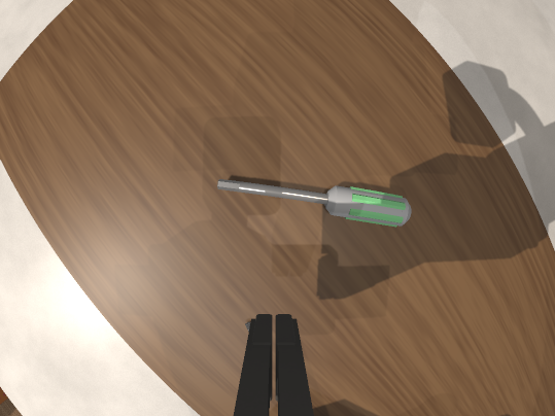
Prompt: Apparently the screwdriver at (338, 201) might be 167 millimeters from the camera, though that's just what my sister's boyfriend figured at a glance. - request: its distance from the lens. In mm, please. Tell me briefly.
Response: I'd estimate 136 millimeters.

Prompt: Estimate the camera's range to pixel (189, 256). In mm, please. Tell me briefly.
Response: Estimated at 149 millimeters.

